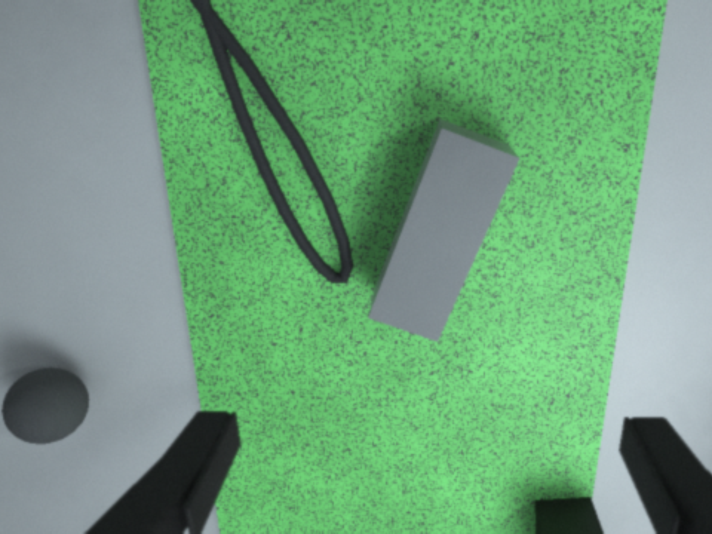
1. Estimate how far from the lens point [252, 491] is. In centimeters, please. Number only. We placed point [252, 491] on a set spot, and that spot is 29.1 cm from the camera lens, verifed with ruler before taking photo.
29.1
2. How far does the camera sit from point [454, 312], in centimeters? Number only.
24.4
